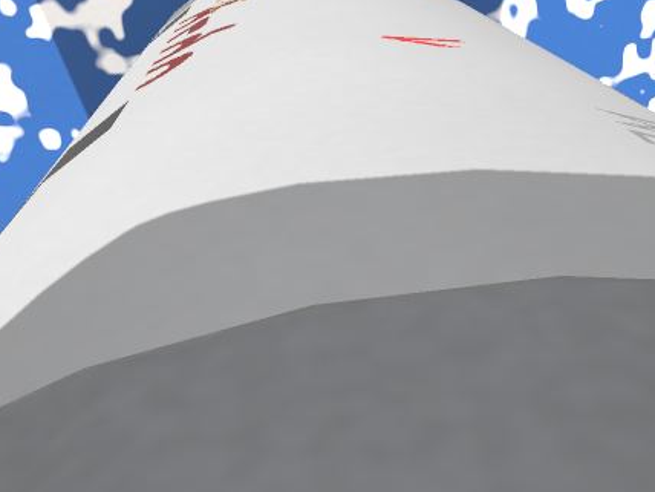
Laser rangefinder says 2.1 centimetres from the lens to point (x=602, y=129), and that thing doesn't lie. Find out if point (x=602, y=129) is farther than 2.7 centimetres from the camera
No.
